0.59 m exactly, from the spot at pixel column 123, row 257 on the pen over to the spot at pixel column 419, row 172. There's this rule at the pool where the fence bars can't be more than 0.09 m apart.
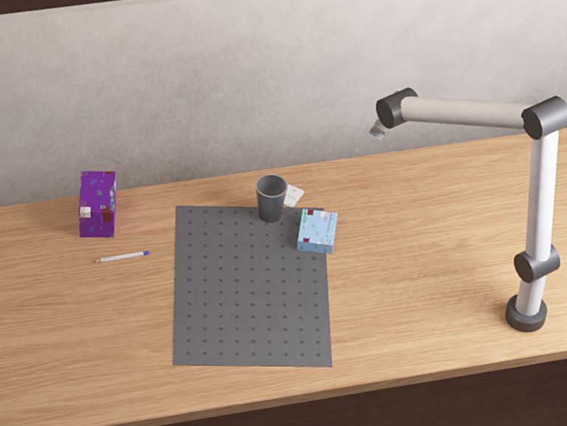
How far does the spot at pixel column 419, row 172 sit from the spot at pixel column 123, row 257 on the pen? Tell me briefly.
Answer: 0.59 m
